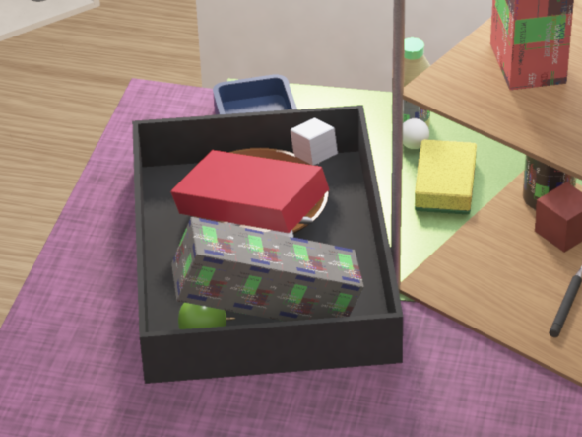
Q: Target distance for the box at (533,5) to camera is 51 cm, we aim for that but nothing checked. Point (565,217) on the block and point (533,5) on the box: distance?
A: 36 cm
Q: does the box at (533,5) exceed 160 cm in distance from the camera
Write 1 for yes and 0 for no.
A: 1
